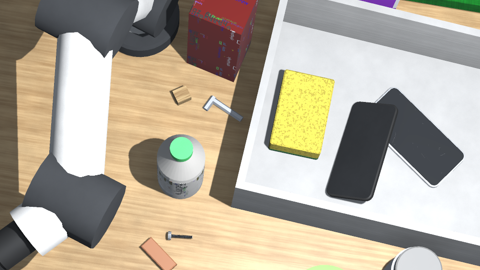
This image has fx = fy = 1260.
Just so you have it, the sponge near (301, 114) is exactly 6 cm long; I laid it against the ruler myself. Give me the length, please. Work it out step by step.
Actual size = 6.0 cm (given)
There's nothing to calculate: the length is 6.0 cm.
